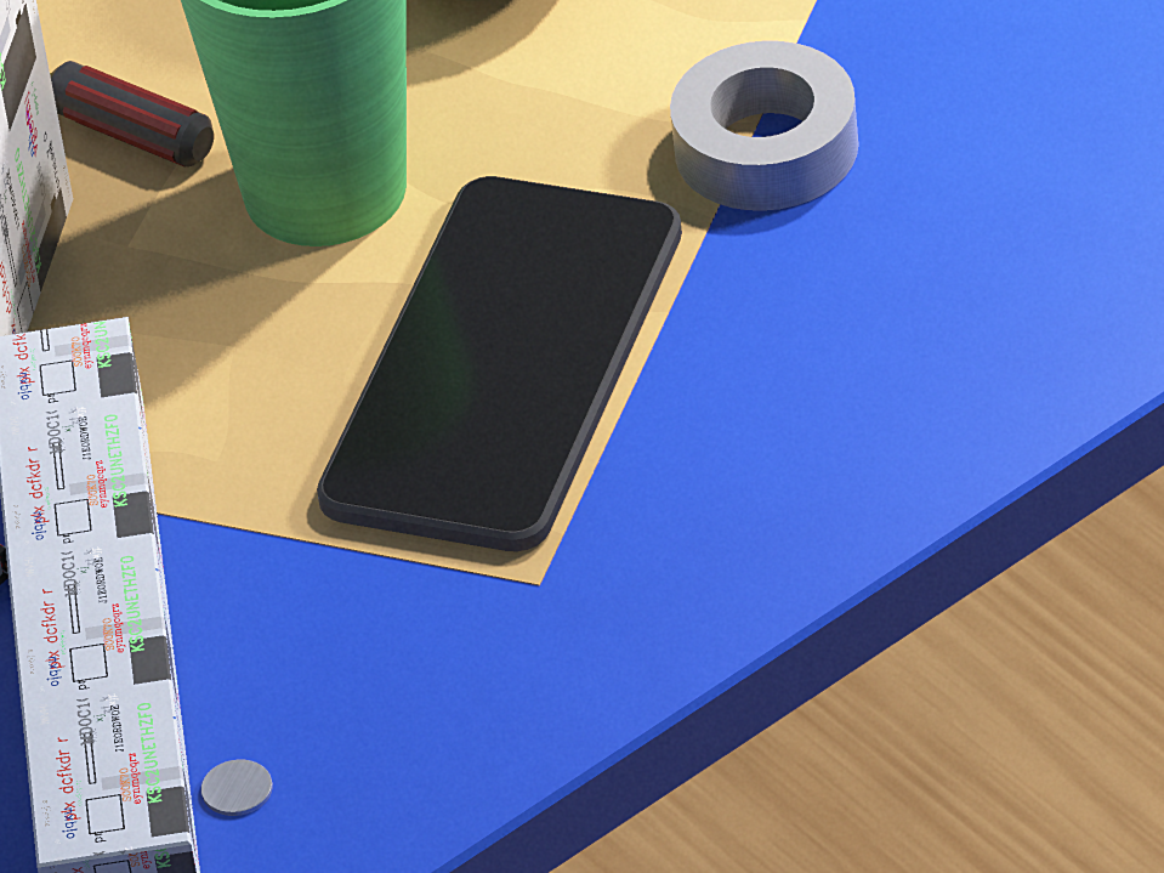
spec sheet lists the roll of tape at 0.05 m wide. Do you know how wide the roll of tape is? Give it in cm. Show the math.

True size = 5.0 cm (your figure)
So the width is 5.0 cm.
